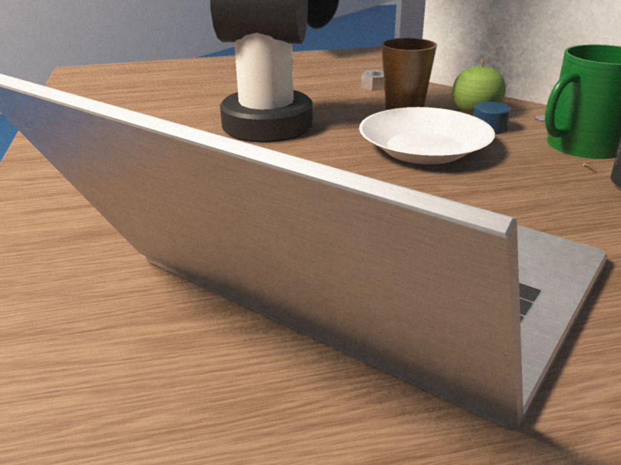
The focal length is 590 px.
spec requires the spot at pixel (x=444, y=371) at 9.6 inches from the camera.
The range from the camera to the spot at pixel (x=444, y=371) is 12.7 inches.
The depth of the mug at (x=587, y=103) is 25.5 inches.
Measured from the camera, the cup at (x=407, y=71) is 29.8 inches away.
